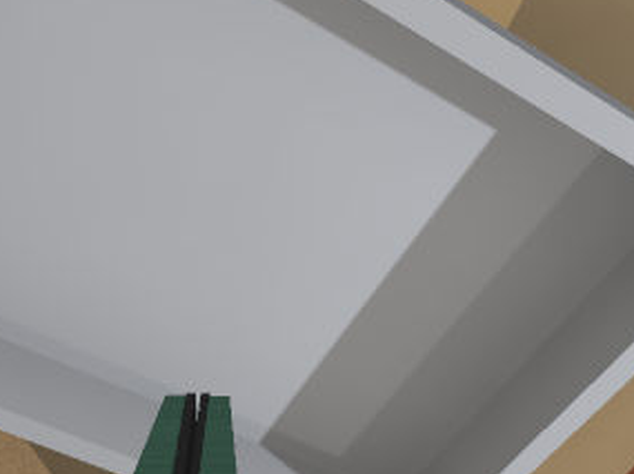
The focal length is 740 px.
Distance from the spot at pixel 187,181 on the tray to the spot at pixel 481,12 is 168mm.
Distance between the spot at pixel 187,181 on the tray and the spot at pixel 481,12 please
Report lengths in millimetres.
168mm
